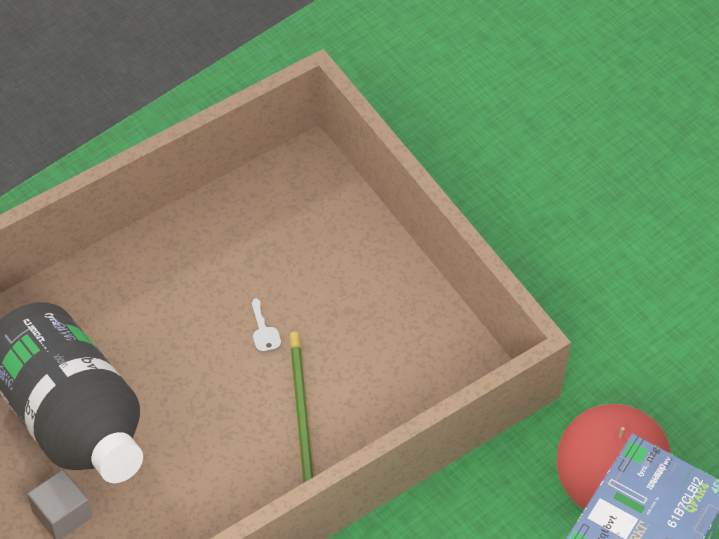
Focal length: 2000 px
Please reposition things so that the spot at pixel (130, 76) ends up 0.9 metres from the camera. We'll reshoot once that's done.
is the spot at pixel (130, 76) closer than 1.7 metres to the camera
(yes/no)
No.
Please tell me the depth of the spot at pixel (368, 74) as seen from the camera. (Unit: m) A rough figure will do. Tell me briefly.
Close to 1.5 metres.
